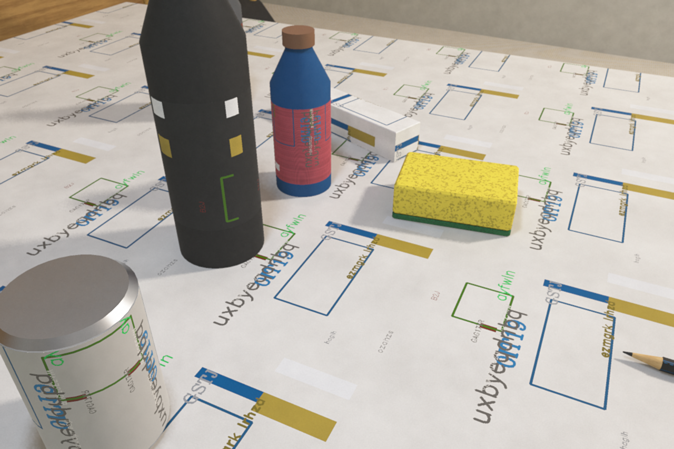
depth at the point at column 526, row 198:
581mm
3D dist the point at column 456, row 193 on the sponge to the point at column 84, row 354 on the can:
346mm
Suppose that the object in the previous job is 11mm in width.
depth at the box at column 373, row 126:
645mm
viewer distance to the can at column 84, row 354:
278mm
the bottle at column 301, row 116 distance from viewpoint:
531mm
